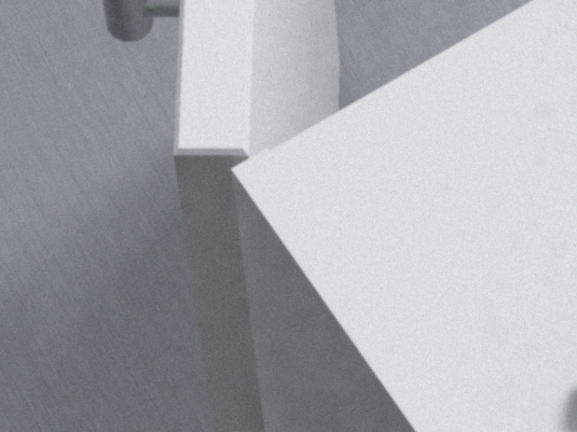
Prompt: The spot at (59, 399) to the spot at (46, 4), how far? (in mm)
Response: Roughly 106 millimeters in a straight line.

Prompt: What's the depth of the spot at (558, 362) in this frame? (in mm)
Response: Looks like 1113 millimeters.

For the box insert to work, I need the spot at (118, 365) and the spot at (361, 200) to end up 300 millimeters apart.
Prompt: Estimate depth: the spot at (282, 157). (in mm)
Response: Around 1135 millimeters.

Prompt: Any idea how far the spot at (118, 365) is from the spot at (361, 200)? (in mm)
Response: Just about 317 millimeters.

